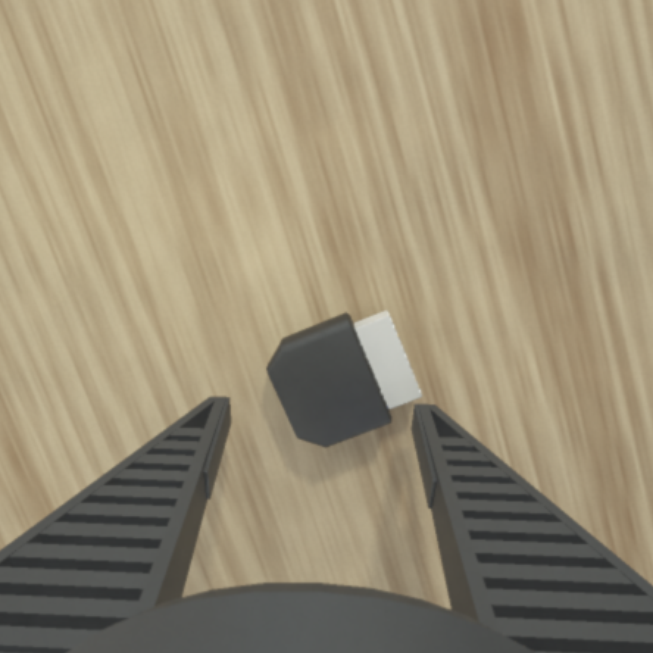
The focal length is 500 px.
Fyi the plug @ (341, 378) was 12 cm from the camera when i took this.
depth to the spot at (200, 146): 11.8 cm
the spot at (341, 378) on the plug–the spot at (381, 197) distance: 4.5 cm
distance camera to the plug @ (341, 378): 12 cm
